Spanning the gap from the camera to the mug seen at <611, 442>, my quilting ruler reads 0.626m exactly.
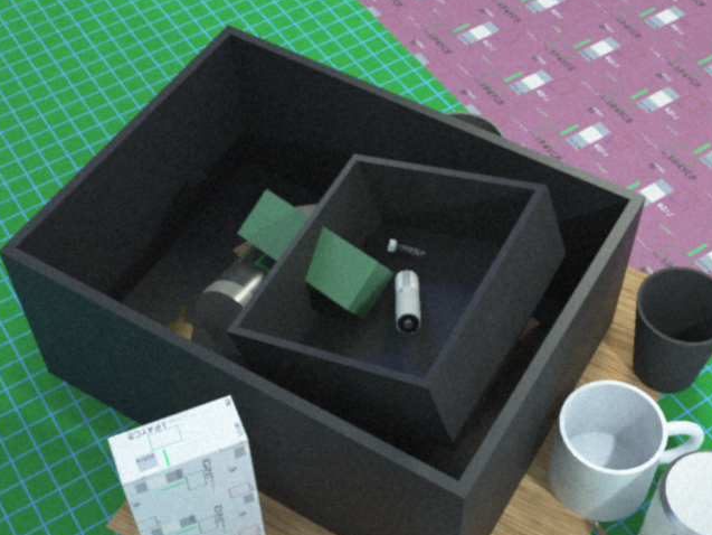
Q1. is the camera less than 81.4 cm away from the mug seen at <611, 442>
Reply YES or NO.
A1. YES.

